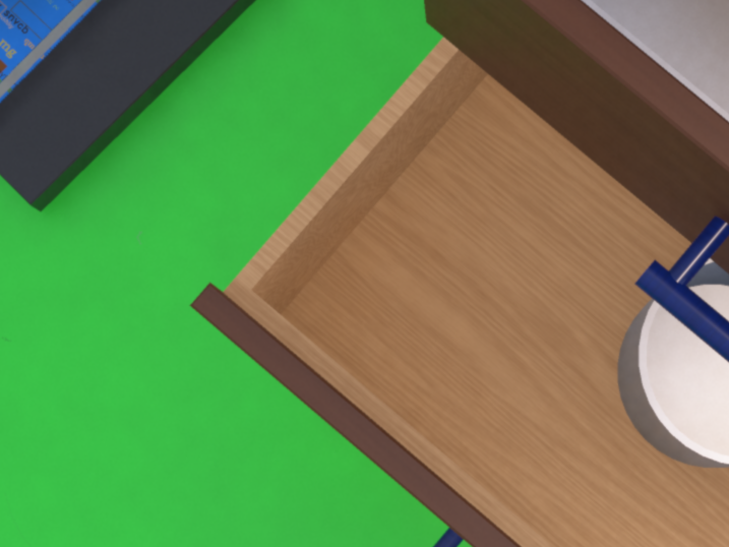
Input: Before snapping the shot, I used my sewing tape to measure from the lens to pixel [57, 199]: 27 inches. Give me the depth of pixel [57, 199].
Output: 27 inches.
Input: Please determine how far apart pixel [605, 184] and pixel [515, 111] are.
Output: ~1.5 inches.
